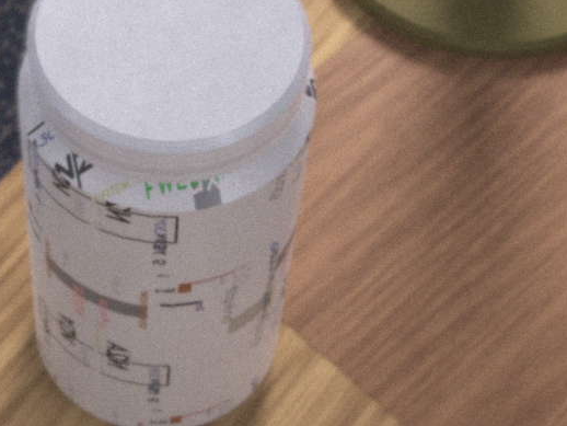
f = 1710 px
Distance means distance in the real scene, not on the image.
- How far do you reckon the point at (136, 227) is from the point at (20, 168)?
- roughly 143 millimeters
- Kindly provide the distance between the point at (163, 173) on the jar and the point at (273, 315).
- roughly 91 millimeters
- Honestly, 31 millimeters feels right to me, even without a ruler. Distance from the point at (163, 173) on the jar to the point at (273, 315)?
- roughly 91 millimeters
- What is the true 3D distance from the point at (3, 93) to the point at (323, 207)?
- roughly 708 millimeters
